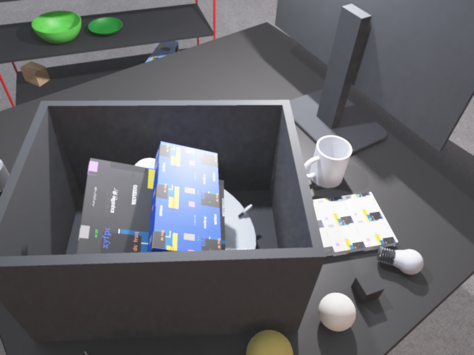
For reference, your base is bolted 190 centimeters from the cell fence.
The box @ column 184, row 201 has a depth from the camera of 55.7 centimeters.
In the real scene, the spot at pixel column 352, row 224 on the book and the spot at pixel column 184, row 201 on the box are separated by 36.1 centimeters, point to point.
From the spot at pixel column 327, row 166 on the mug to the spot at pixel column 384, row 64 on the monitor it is 22.2 centimeters.
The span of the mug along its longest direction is 10.7 centimeters.
